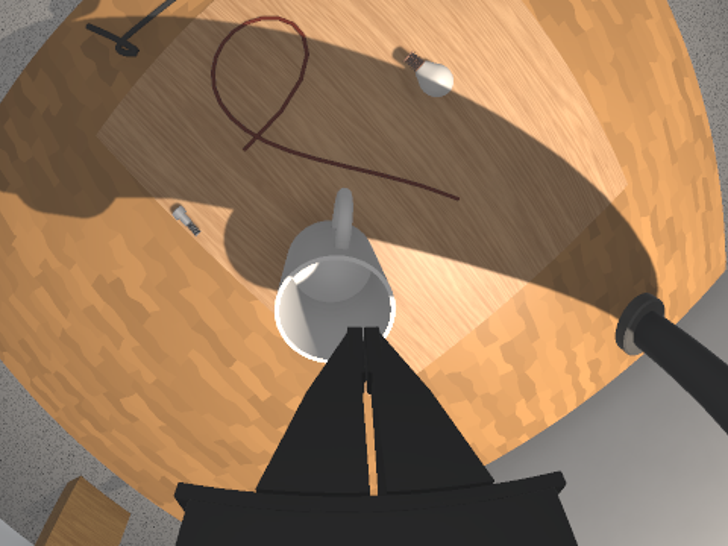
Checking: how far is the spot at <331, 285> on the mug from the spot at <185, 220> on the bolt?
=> It's about 14.8 cm.
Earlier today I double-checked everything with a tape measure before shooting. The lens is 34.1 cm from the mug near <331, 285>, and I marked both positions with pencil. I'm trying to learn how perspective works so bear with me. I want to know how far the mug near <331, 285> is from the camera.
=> It's 34.1 cm away.
